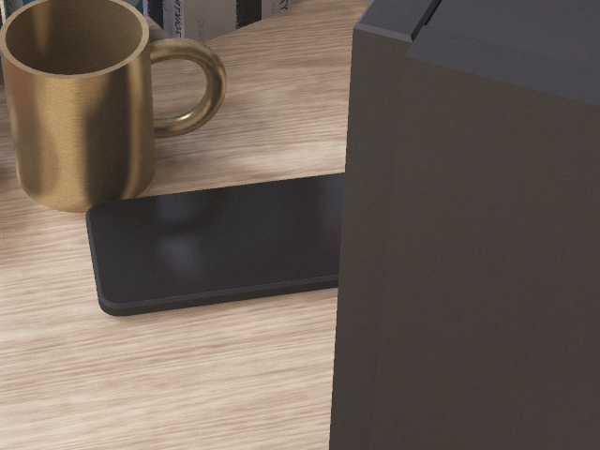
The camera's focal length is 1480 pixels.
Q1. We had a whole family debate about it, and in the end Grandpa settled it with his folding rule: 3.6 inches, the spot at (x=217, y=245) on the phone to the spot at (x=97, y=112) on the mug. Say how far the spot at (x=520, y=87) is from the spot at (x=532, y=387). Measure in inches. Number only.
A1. 3.9

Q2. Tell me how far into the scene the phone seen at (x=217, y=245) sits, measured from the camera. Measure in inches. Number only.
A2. 30.2

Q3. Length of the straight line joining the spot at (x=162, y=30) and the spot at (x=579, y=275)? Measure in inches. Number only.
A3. 23.1

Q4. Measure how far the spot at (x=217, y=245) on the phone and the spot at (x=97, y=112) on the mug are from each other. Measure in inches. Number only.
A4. 3.6

